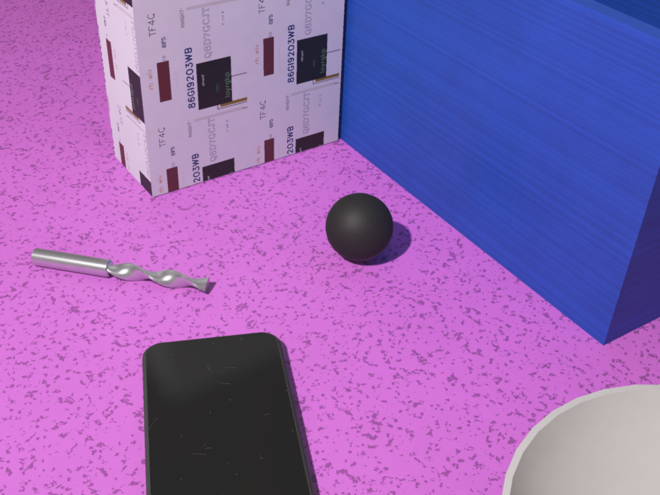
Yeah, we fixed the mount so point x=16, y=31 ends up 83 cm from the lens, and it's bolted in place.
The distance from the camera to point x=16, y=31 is 83 cm.
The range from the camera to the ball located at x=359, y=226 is 52 cm.
